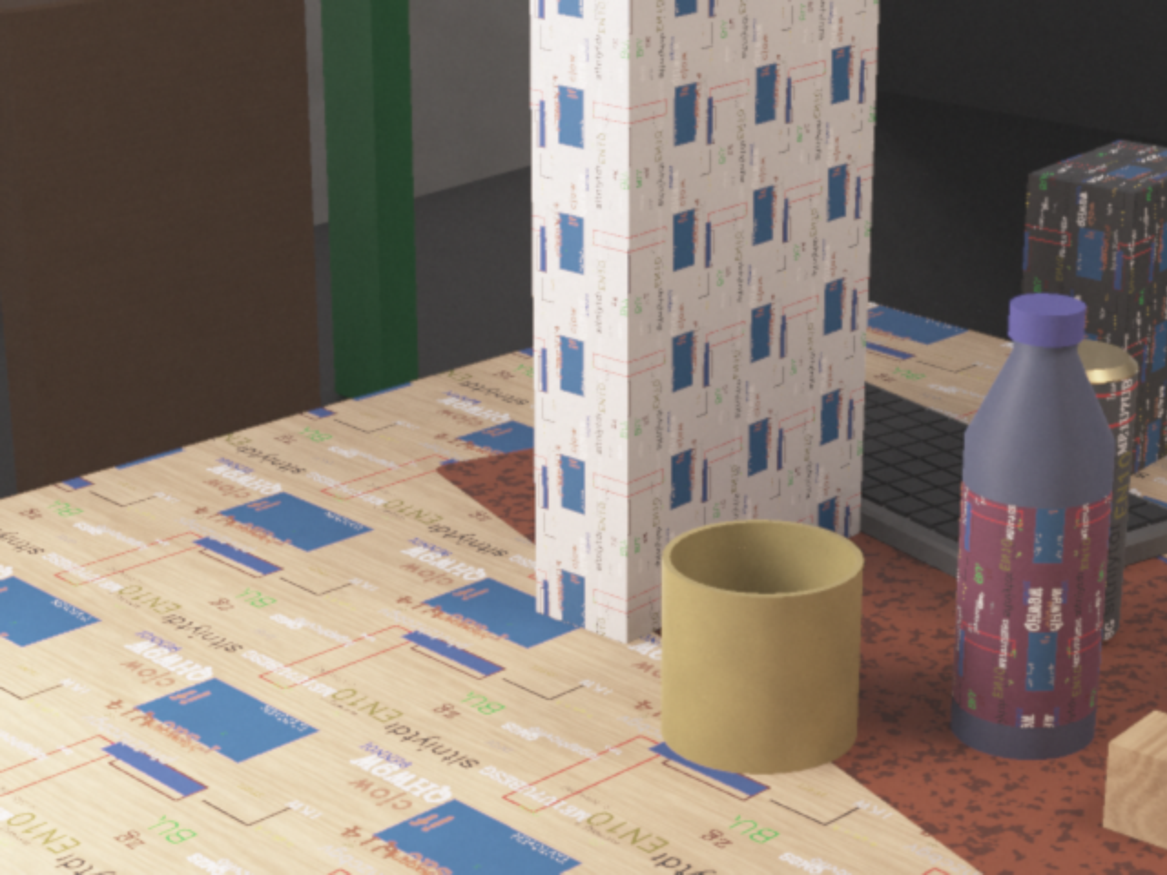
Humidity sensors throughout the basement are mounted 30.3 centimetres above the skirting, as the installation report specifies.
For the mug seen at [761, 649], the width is 8 centimetres.
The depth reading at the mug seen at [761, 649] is 103.7 centimetres.
